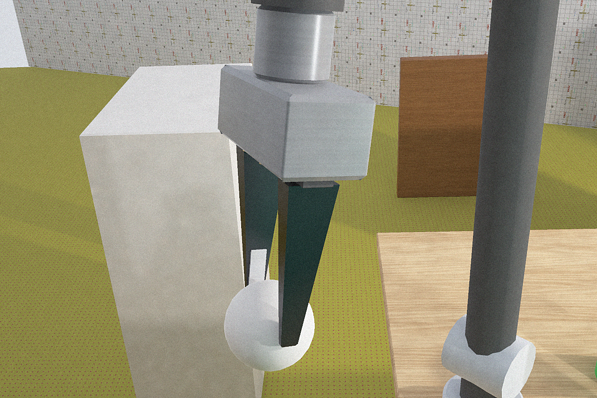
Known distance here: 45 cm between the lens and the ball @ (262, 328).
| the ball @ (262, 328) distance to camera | 45 cm. |
